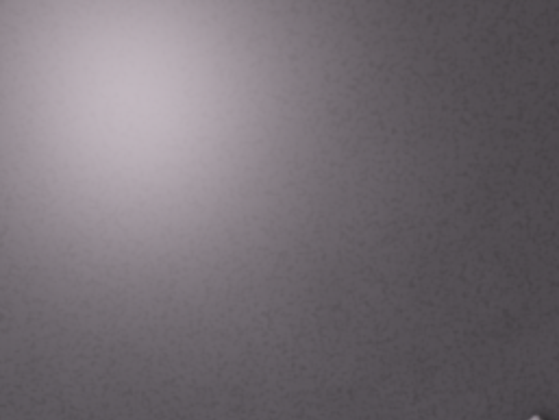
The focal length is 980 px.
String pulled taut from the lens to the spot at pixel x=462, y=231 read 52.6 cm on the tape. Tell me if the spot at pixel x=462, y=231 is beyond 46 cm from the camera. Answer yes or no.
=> yes
